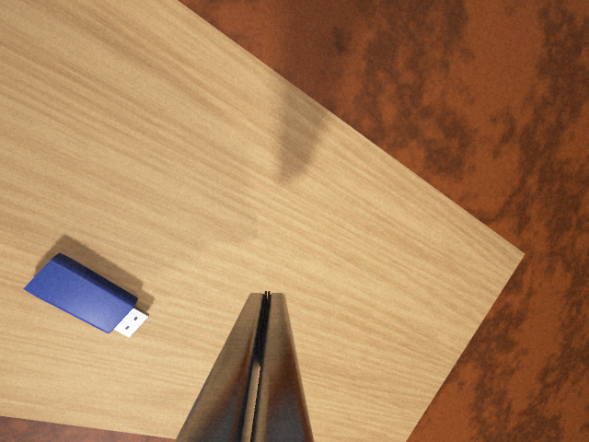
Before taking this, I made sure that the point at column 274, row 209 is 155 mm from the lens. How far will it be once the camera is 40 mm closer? 115 mm
